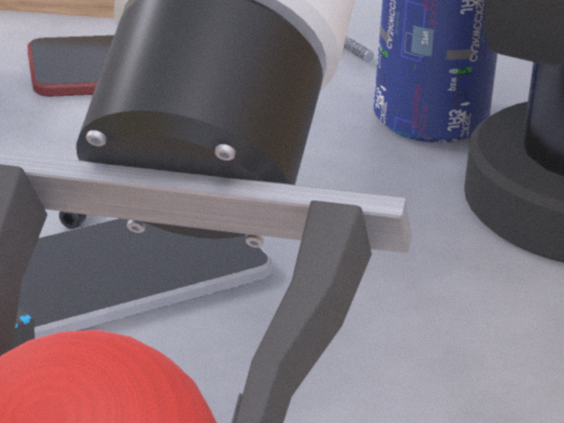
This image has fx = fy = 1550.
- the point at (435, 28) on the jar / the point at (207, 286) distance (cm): 21.7
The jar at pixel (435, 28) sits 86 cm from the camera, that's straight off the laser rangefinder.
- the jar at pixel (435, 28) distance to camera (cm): 86
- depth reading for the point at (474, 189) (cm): 82.1
